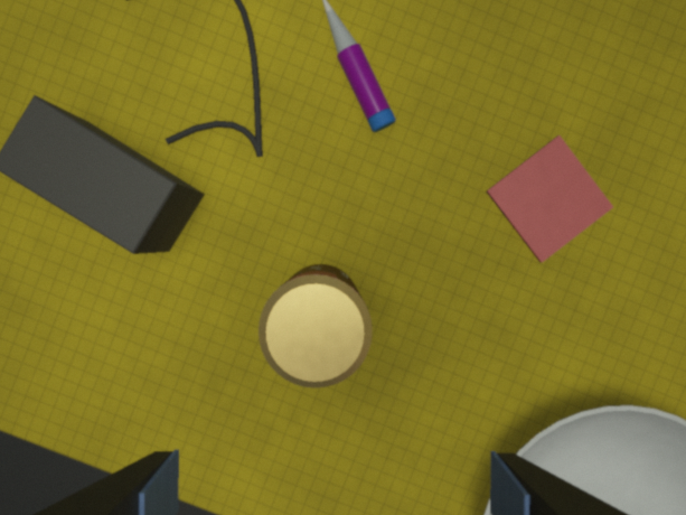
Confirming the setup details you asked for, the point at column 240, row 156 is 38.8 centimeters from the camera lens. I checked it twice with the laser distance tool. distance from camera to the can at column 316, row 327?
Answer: 25.8 centimeters
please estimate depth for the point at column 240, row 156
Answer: 38.8 centimeters
